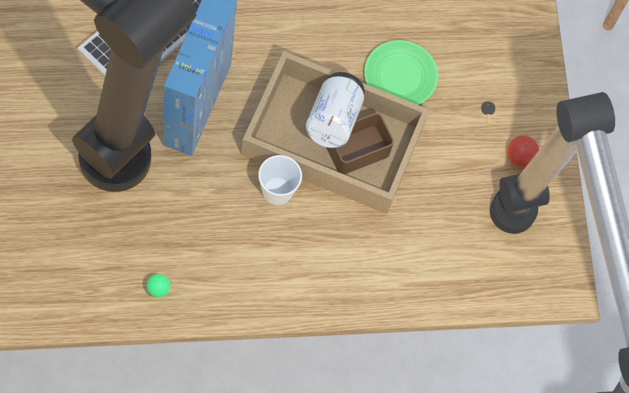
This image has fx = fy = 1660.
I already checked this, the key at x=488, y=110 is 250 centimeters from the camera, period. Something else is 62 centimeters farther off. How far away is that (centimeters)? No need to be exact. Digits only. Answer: 312
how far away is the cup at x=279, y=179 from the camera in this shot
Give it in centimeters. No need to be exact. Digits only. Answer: 243
